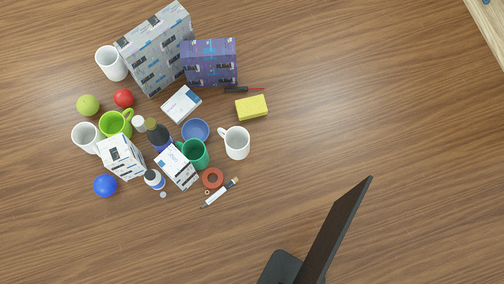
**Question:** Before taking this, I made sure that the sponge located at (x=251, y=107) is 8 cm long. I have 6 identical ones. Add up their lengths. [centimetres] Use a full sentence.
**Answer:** It works out to 48 cm.

